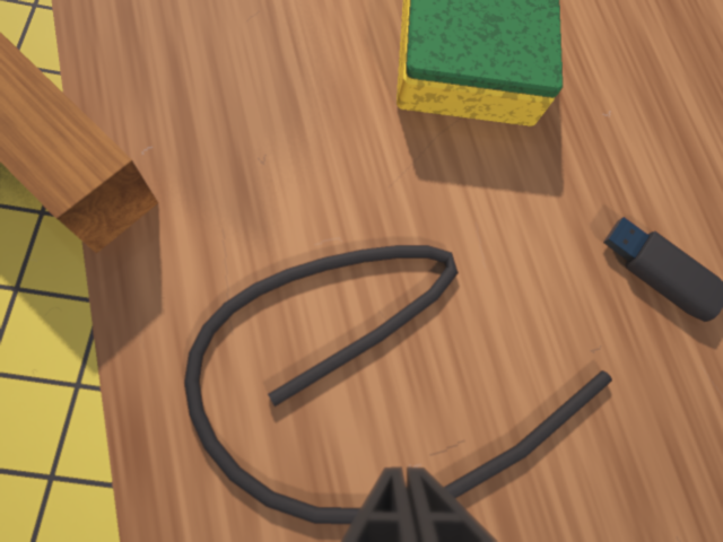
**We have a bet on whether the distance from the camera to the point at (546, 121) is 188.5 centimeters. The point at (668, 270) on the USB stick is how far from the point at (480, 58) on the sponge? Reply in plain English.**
The distance is about 10.3 centimeters.

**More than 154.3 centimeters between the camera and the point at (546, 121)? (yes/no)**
no

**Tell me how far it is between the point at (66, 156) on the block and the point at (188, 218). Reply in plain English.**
Looks like 4.4 centimeters.

